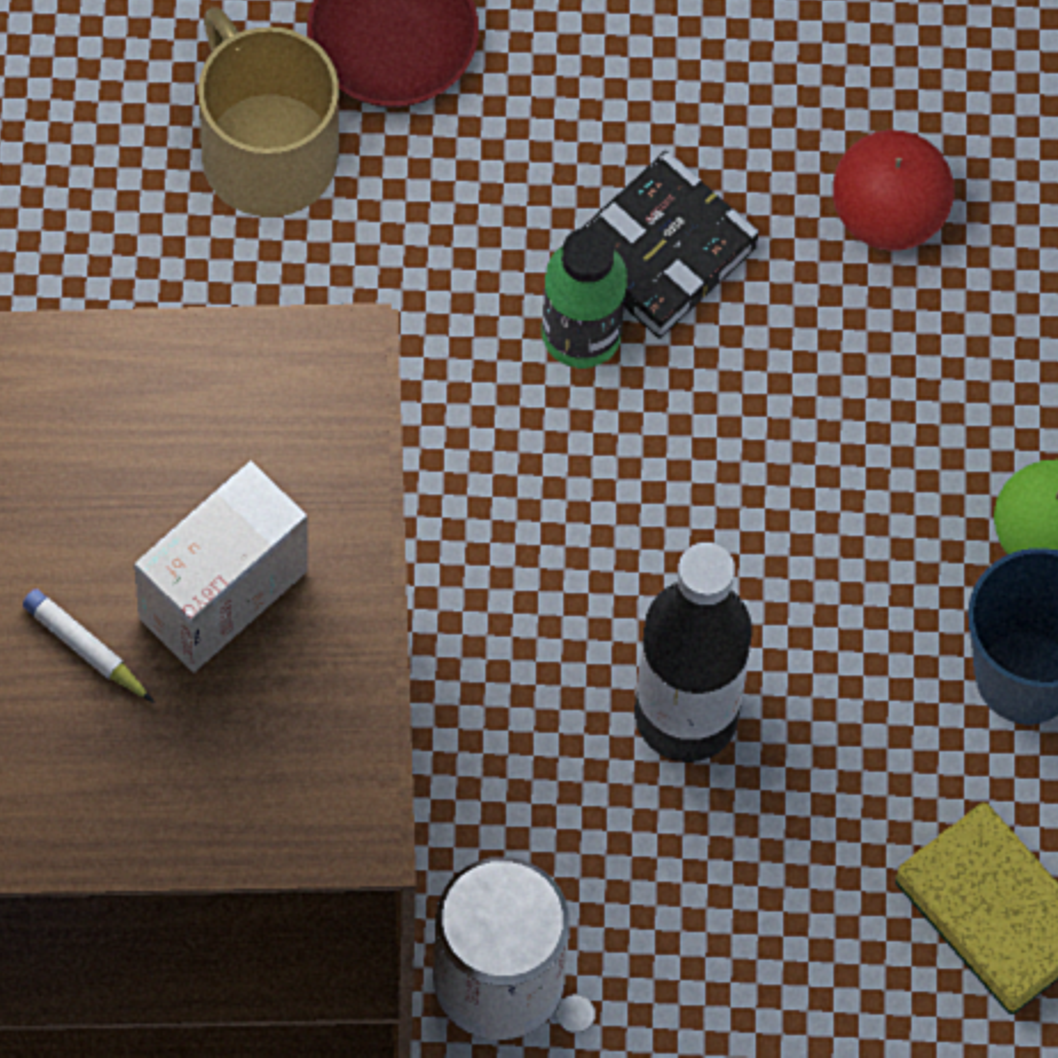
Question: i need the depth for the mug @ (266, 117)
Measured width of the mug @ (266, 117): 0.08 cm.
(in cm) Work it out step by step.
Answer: 0.08 cm can't be right, so I'll go by the picture.
True span: about 8.2 cm
Opposite edges: (200, 112), (337, 112)
Apparent span = 337 - 200 = 137 px
Focal length: about 6490 px
Depth = focal length * true span / apparent span = 6490 * 8.2 / 137 = 388.5 cm
